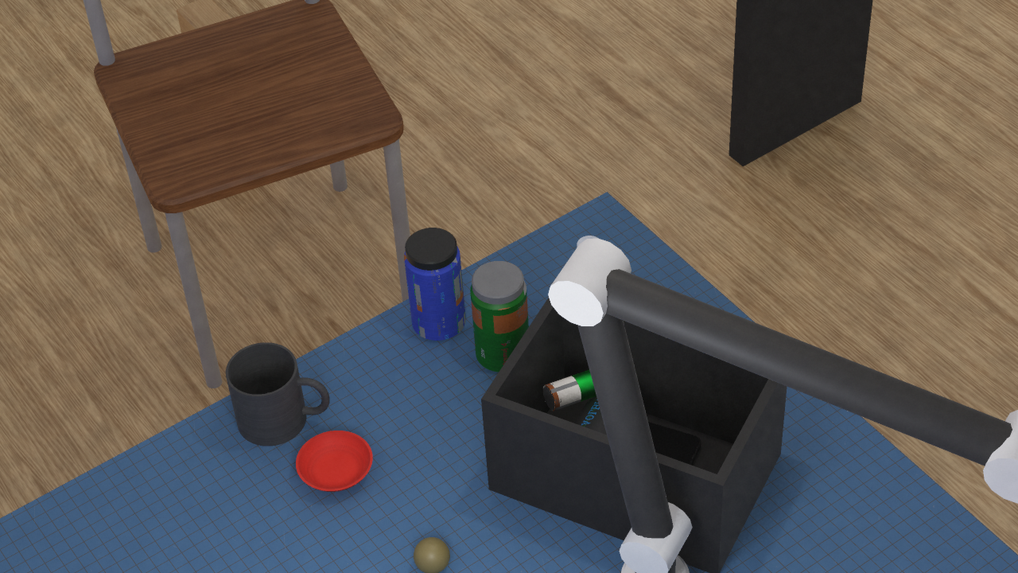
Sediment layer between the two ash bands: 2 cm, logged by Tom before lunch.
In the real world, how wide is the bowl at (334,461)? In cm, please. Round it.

It's about 9 cm across.

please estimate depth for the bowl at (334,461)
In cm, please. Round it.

The bowl at (334,461) sits about 235 cm away.

